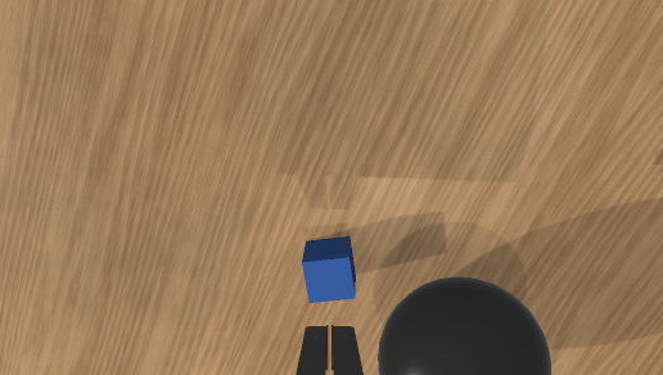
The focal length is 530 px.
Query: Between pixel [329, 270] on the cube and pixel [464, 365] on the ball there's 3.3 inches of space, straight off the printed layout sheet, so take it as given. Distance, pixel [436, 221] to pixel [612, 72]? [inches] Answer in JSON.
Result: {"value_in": 4.5}
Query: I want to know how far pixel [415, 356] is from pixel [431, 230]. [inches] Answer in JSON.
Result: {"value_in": 3}
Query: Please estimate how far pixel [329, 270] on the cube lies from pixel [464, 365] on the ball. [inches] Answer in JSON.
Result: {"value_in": 3.3}
